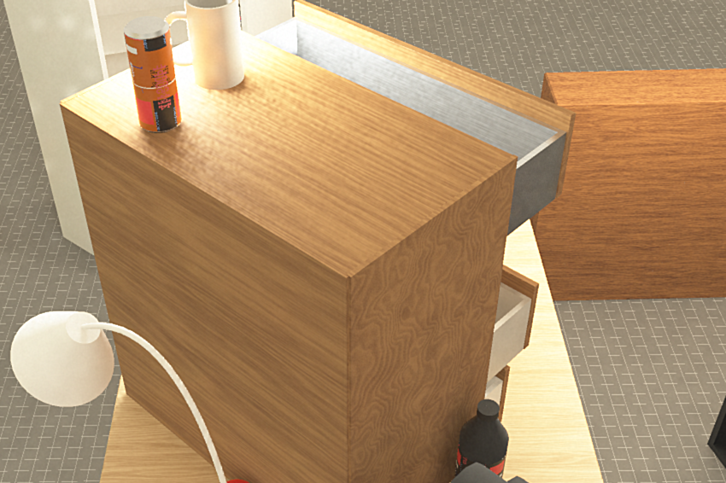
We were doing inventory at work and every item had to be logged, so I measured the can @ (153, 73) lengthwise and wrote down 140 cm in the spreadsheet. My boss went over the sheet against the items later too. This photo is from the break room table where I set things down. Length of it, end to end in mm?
It looks closer to 140 mm, so I'd double-check that 140 cm.

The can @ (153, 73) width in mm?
50 mm

